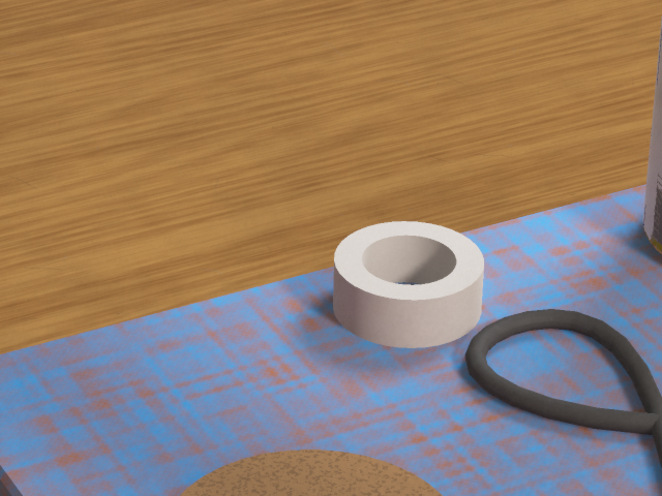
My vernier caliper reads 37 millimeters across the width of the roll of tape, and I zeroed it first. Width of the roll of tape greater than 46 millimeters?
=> no
